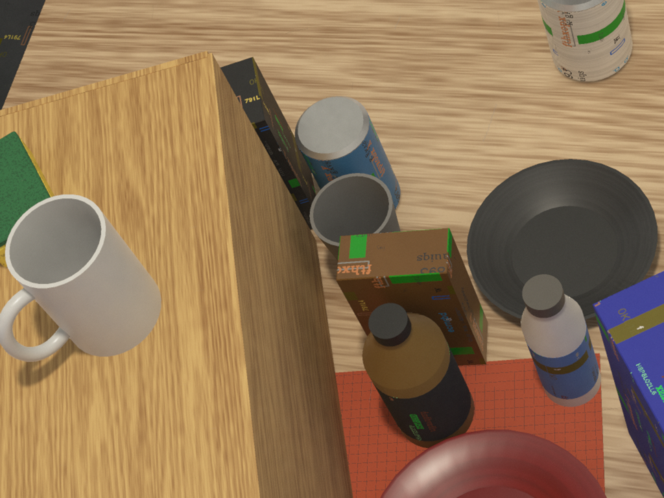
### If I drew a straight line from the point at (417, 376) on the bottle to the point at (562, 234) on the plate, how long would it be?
Approximately 24cm.

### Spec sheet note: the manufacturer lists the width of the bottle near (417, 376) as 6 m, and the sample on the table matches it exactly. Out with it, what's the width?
I think there's been a mix-up: it looks like 6cm, not 6 m.

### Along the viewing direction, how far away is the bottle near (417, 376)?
Approximately 117cm.

